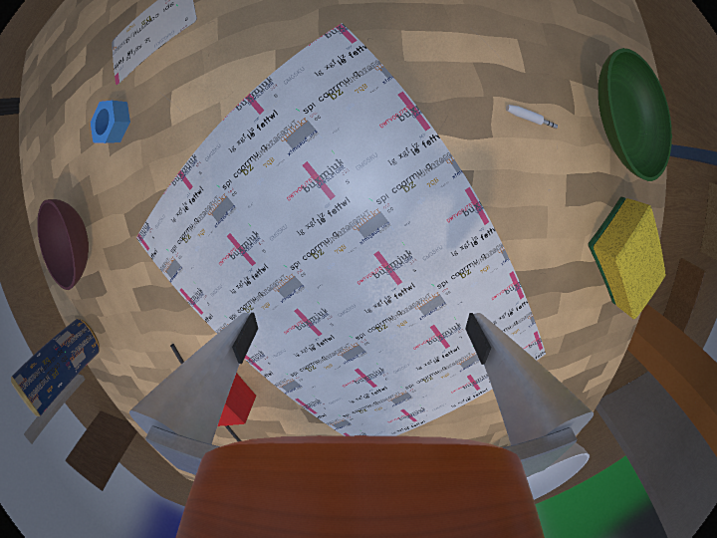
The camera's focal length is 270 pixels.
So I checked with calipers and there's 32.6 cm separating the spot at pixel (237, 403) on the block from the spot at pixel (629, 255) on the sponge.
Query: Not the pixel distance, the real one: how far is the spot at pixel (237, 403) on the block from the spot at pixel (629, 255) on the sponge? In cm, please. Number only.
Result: 32.6
